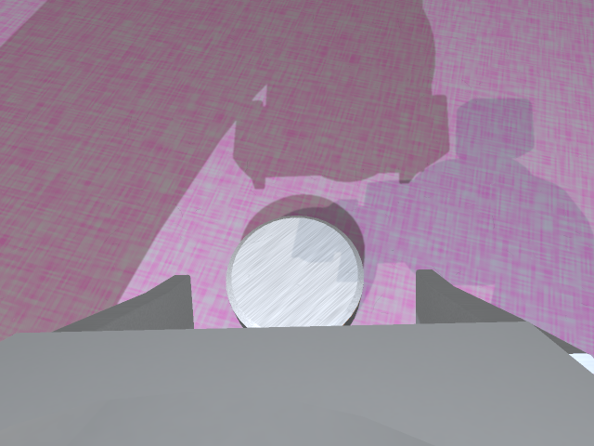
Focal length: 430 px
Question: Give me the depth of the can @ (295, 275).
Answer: 262 mm

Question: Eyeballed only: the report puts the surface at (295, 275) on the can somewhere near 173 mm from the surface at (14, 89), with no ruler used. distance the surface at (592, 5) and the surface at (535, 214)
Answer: 290 mm

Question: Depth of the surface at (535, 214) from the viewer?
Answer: 316 mm

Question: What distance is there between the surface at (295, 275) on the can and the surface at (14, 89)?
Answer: 319 mm

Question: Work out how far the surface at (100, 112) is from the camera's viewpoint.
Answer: 382 mm

